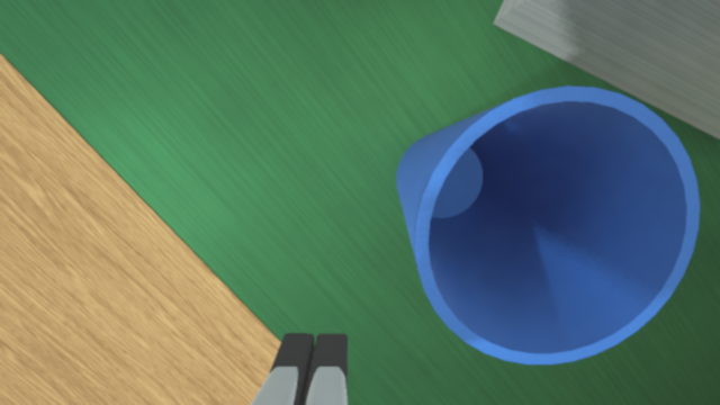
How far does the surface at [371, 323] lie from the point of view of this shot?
About 19.6 cm.
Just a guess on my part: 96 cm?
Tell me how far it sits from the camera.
Approximately 19.6 cm.
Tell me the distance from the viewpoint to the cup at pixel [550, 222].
12.6 cm or so.
